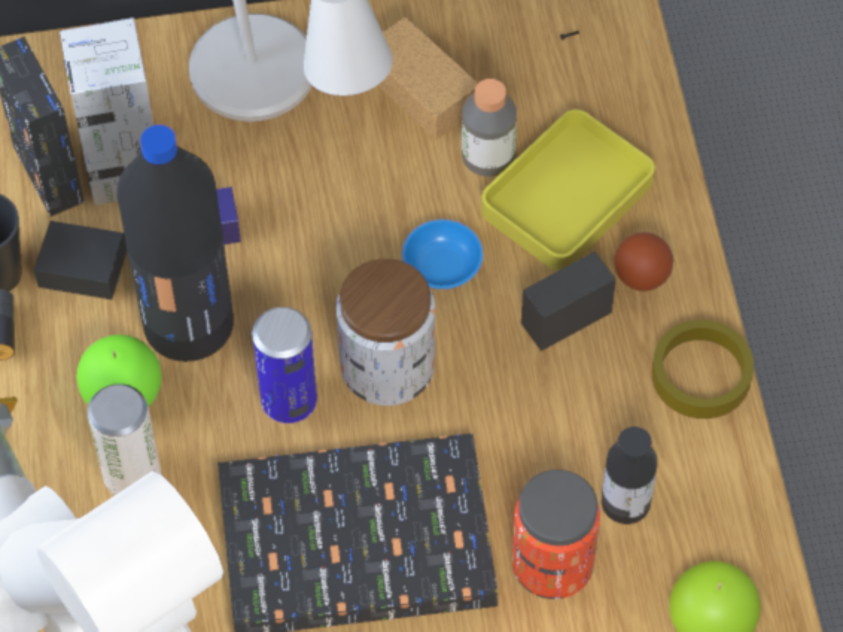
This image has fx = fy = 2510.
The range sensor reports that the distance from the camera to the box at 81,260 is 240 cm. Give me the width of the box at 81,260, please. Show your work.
Distance from the camera ≈ 240.0 cm (from the question)
Endpoints: (40, 253), (120, 266)
Size in pixels = sqrt((120 - 40)^2 + (266 - 253)^2) = 81 px
True size = distance from the camera * size in pixels / focal length = 240.0 * 81 / 2510 = 7.7 cm
